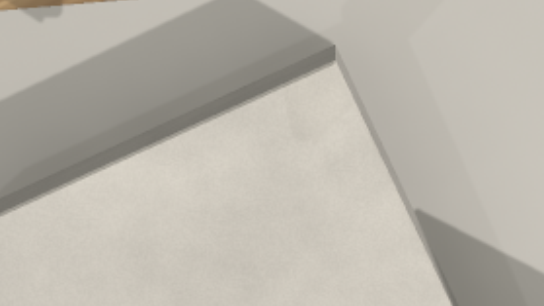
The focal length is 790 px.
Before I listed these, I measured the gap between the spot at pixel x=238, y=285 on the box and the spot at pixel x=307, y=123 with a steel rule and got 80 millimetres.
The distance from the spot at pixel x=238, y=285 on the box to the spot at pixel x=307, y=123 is 80 millimetres.
